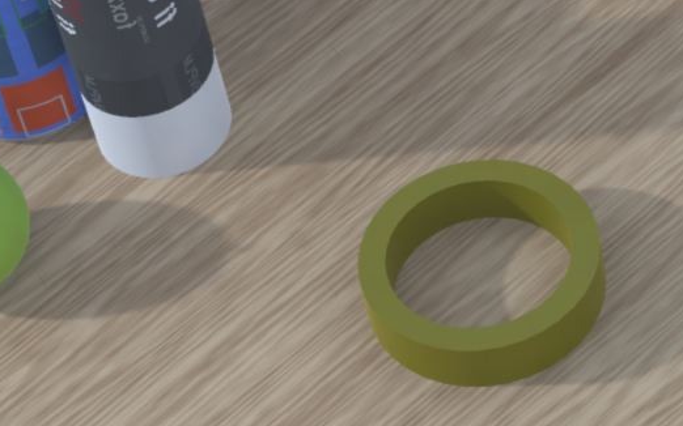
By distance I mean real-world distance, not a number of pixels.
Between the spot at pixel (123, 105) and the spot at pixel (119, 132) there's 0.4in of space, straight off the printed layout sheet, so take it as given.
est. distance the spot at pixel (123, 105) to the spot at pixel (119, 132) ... 0.4in.
